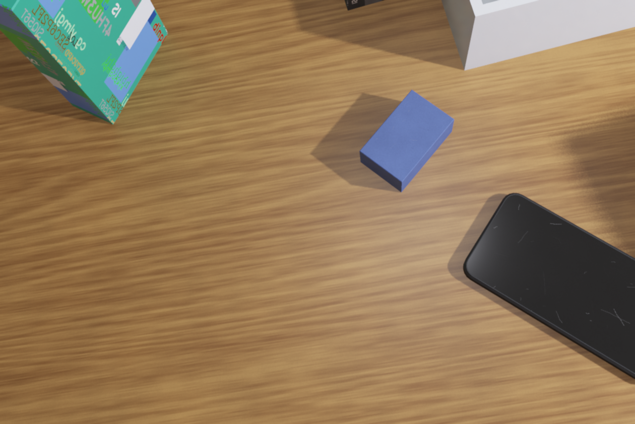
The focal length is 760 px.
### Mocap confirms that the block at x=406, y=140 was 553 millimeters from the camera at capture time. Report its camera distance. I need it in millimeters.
553 mm

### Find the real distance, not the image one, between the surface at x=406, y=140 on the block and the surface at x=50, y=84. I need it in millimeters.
Roughly 297 mm

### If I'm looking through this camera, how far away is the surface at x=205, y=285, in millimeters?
Roughly 561 mm

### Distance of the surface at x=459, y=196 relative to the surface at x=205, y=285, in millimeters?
Roughly 200 mm

